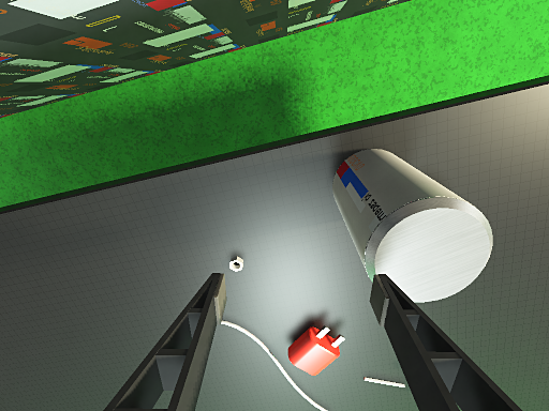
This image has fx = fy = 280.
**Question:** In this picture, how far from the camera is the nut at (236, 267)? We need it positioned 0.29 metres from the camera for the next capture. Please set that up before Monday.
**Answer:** Approximately 0.299 metres.

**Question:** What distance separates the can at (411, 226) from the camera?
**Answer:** 0.142 metres, roughly.

